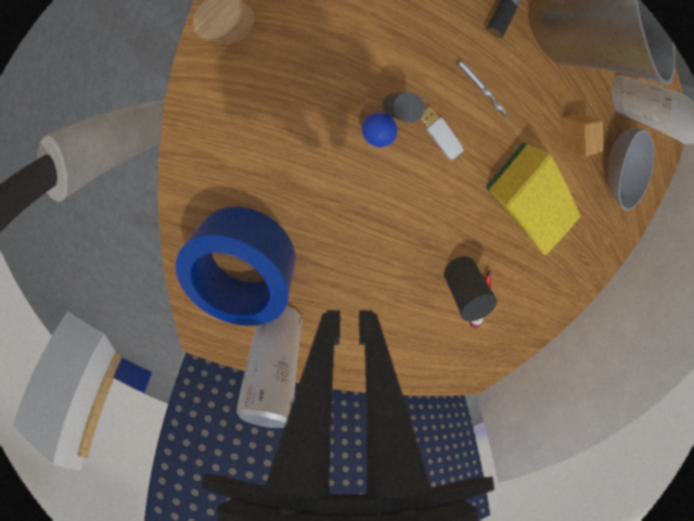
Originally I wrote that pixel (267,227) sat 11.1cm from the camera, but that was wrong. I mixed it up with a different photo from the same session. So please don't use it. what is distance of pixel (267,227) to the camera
19.5cm

